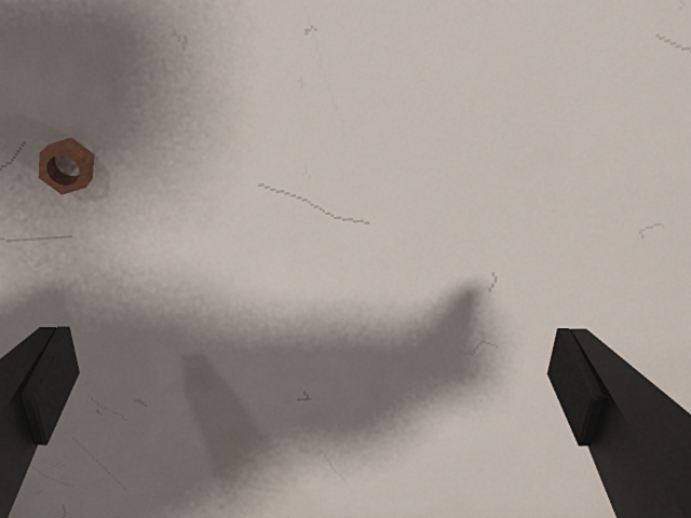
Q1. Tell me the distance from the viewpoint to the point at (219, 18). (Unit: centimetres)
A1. 13.2 cm

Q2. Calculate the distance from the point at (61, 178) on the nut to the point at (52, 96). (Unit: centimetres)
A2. 1.7 cm

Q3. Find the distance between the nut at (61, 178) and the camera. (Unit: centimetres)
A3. 14.4 cm

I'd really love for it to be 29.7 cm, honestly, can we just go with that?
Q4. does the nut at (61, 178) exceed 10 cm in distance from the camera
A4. yes

